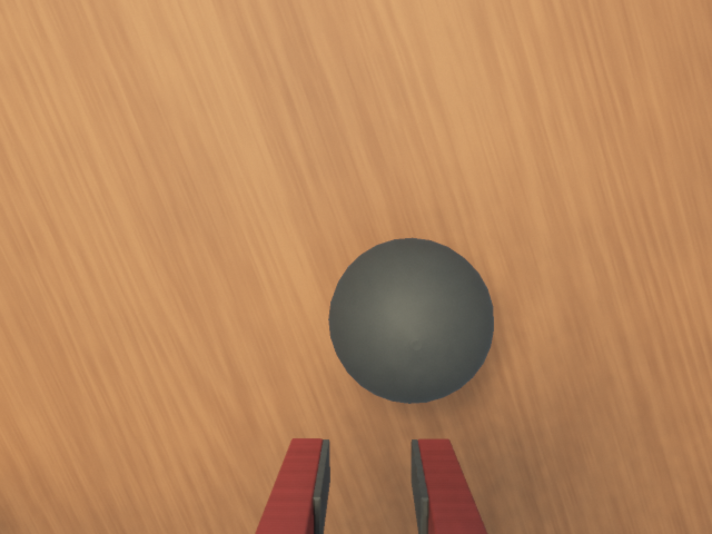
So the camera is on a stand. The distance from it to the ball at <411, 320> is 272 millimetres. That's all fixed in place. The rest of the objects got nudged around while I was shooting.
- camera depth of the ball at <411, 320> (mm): 272
